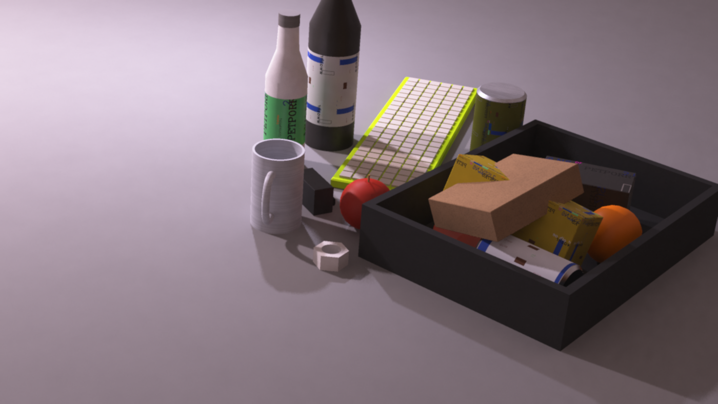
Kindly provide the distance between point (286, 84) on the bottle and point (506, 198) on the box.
0.4 metres
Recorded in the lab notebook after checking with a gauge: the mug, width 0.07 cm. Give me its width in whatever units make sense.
0.07 cm can't be right. It looks like about 0.07 metres.
